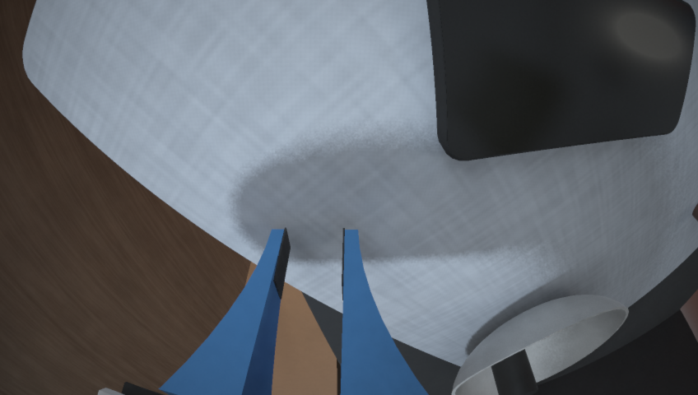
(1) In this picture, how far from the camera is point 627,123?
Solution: 90 millimetres.
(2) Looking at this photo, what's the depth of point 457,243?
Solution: 142 millimetres.
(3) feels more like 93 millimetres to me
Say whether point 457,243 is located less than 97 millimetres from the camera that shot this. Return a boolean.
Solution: False
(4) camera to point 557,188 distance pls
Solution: 123 millimetres.
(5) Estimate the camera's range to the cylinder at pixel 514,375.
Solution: 179 millimetres.
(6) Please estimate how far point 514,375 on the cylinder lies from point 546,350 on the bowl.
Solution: 98 millimetres.
